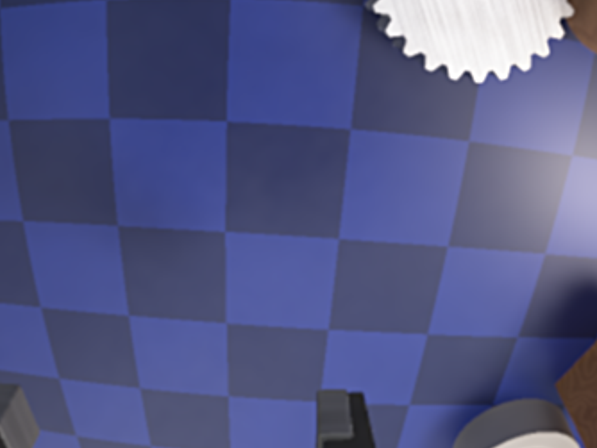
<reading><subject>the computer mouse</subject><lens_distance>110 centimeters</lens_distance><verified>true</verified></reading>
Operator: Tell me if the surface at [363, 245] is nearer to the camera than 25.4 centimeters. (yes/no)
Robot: Yes
